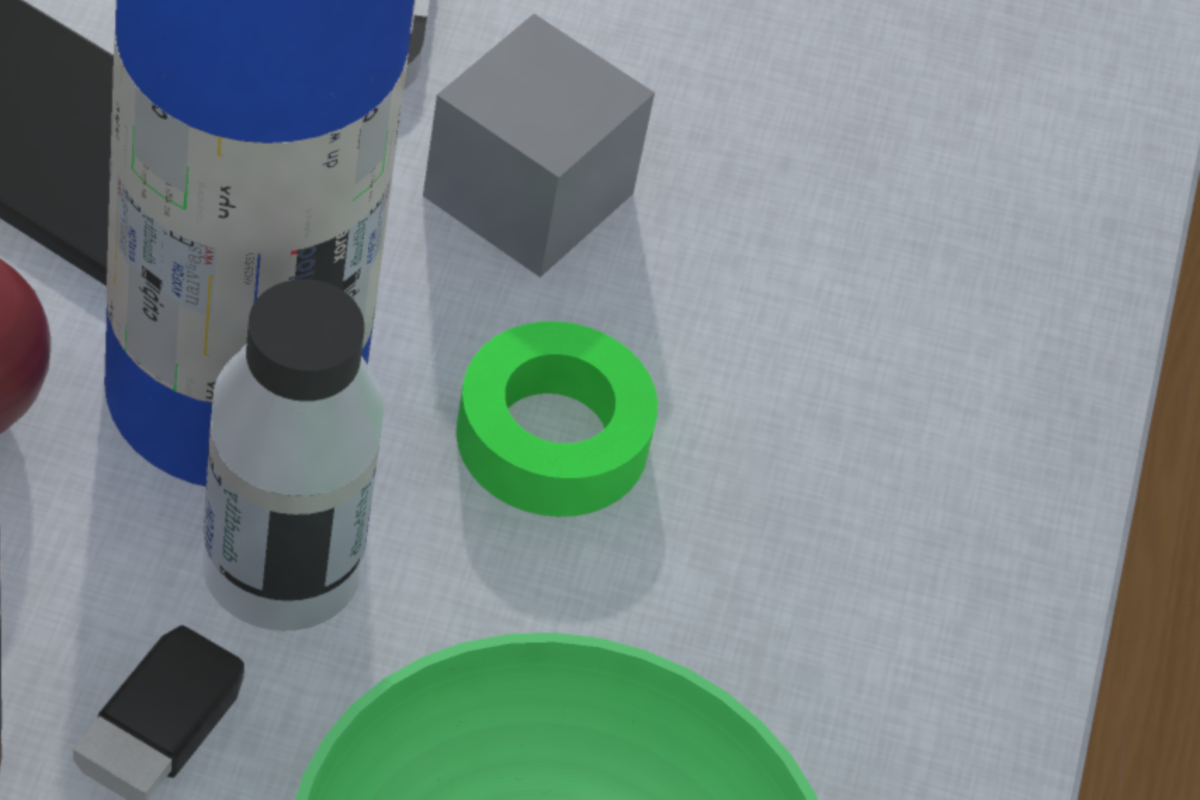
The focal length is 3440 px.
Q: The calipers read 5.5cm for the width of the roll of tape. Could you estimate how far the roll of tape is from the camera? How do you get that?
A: Physical size = 5.5 cm (your figure)
Opposite edges: (461, 396), (649, 441)
Size in the image = sqrt((649 - 461)**2 + (441 - 396)**2) = 193 px
Distance from the camera = focal length * physical size / size in the image = 3440 * 5.5 / 193 = 98.0 cm
